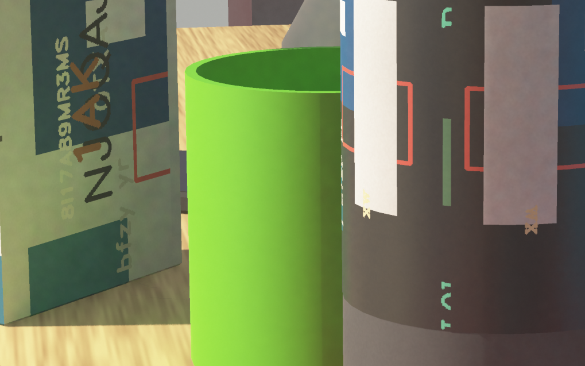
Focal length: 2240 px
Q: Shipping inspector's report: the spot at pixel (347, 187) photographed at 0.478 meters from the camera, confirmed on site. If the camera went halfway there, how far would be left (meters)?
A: 0.239 meters
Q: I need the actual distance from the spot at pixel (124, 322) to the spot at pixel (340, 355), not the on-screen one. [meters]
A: 0.092 meters
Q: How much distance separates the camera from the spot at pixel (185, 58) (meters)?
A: 1.066 meters
